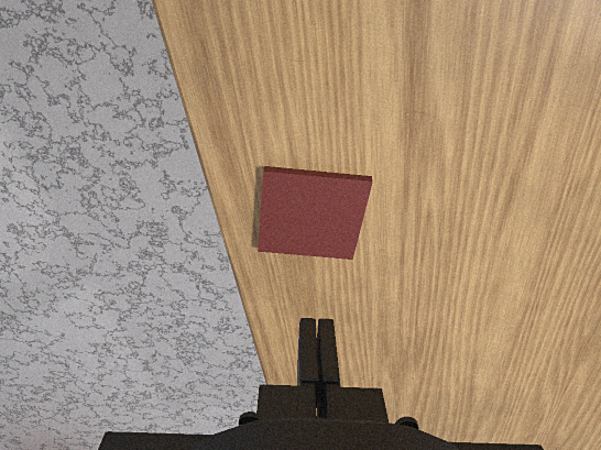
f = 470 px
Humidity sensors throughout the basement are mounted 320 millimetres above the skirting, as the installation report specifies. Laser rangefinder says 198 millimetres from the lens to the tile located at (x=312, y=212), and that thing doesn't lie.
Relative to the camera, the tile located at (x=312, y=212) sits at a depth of 198 millimetres.
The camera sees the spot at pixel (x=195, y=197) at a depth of 1097 millimetres.
